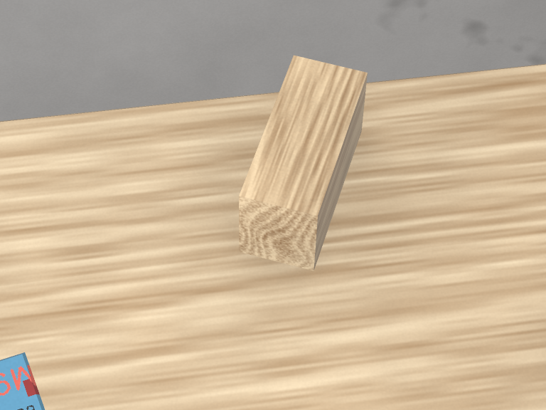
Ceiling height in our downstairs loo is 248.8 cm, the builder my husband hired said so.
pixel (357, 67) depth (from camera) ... 59.7 cm
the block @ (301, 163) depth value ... 46.7 cm
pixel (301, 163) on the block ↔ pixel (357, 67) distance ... 13.7 cm
